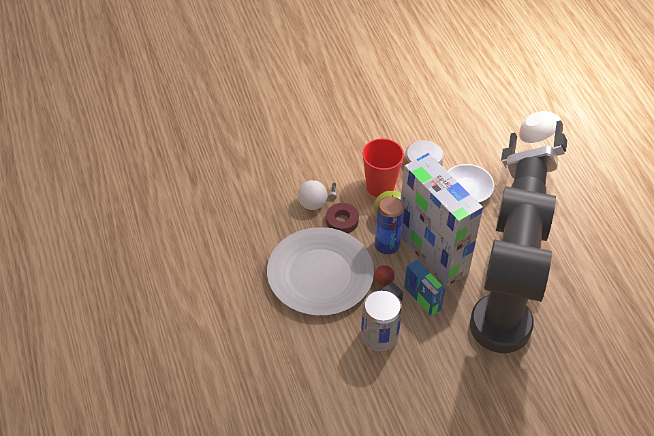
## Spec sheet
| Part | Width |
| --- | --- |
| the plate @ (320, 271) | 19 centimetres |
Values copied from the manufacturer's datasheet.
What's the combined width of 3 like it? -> 57 centimetres.
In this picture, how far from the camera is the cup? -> Approx. 192 centimetres.
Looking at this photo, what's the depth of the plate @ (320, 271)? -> Approx. 181 centimetres.
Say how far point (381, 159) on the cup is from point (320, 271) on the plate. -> Approx. 26 centimetres.
